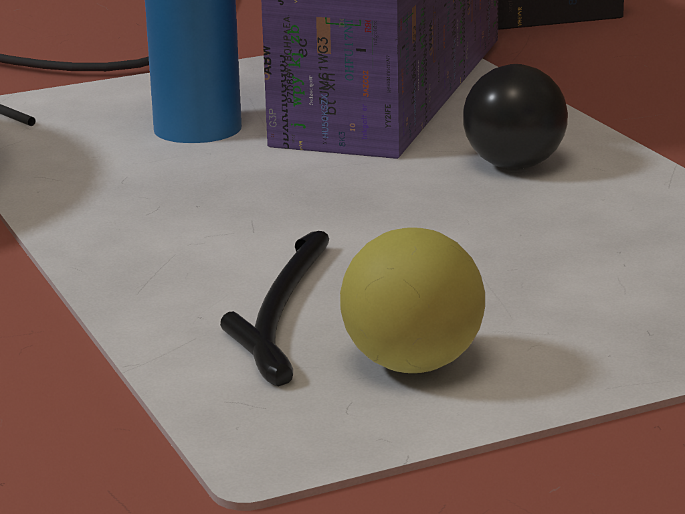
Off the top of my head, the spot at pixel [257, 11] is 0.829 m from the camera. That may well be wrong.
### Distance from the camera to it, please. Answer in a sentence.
The camera depth at the spot at pixel [257, 11] is 0.915 m.

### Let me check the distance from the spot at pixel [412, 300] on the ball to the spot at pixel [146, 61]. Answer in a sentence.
In the real scene, the spot at pixel [412, 300] on the ball and the spot at pixel [146, 61] are separated by 0.346 m, point to point.

